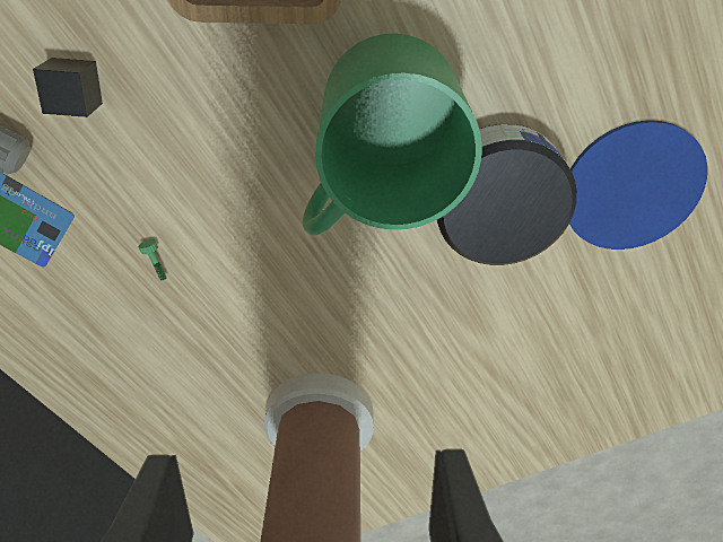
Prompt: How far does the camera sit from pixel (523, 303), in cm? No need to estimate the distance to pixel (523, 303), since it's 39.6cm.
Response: 39.6cm.

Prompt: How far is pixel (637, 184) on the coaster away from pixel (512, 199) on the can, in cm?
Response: 8.4cm.

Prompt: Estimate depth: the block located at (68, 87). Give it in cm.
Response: 29.5cm.

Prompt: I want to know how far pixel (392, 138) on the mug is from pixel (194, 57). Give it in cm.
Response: 11.1cm.

